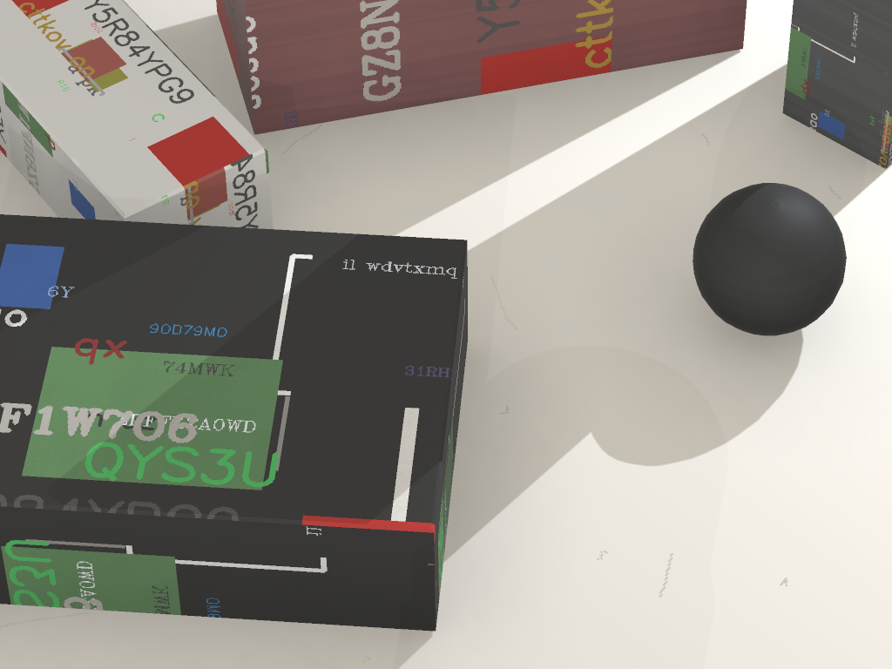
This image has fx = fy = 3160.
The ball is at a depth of 34.1 inches.
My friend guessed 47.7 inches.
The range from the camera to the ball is 34.1 inches.
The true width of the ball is 1.7 inches.
